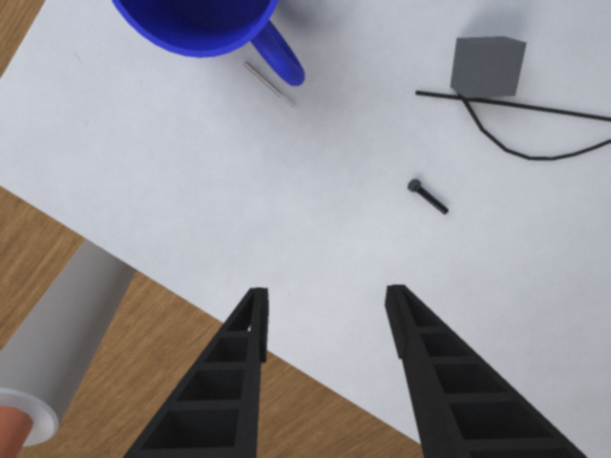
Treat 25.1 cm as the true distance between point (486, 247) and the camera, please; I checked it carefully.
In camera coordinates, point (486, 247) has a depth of 25.1 cm.
